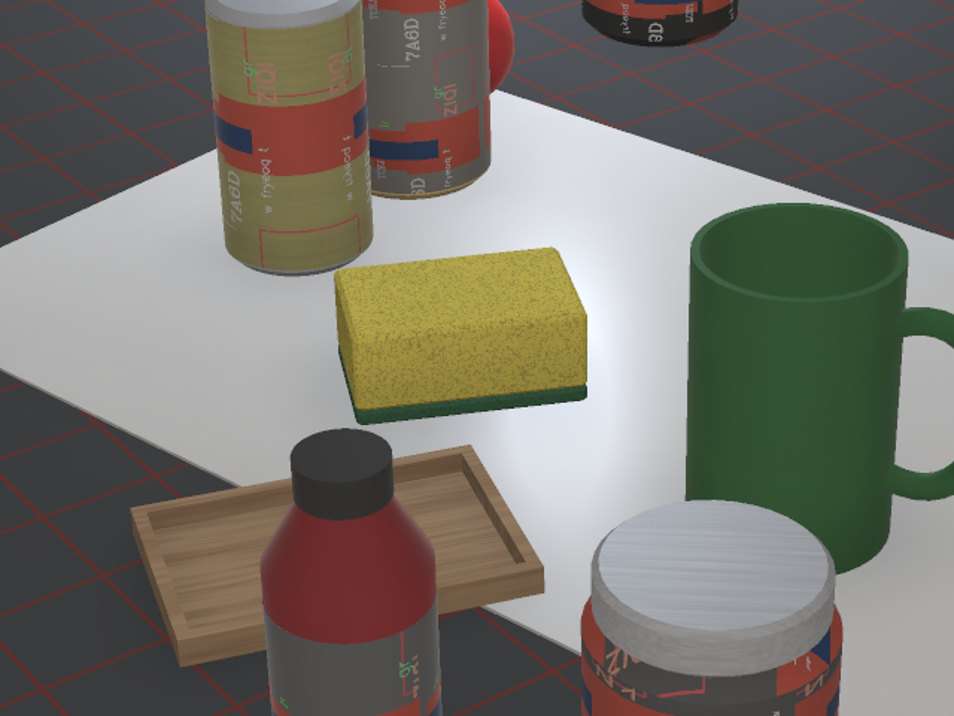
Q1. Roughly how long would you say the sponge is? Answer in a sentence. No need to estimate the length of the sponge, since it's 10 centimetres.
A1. The overall length of the sponge works out to 10 centimetres.

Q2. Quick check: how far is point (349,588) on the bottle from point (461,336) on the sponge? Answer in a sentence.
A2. A straight line from point (349,588) on the bottle to point (461,336) on the sponge would be 25.1 centimetres long.

